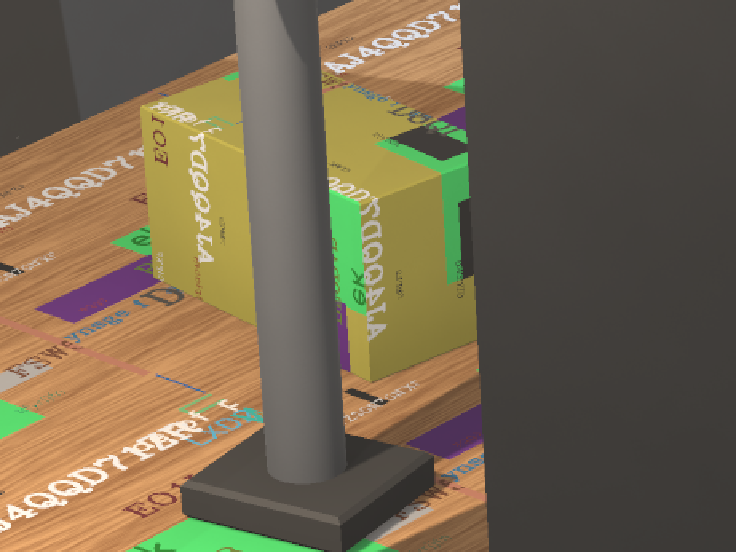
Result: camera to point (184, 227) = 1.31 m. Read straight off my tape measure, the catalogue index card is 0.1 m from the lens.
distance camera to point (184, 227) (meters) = 1.31
